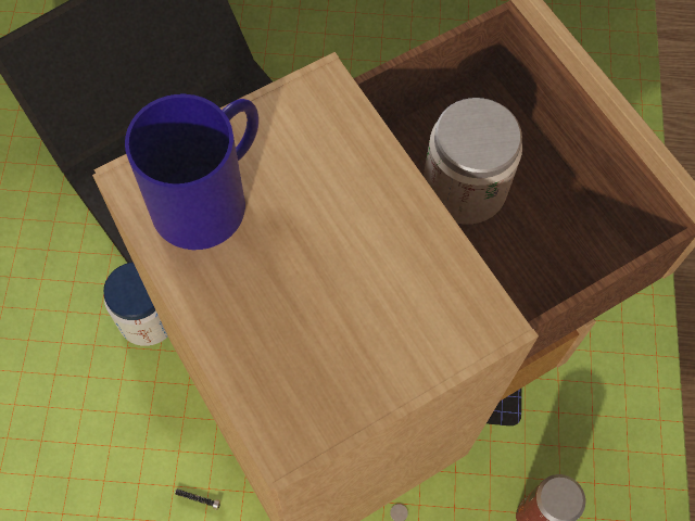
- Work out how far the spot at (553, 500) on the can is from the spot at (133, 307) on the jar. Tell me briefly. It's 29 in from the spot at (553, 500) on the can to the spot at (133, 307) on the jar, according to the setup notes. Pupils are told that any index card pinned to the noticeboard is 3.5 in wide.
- 29 in
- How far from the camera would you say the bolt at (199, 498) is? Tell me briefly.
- 63.2 in from the camera.
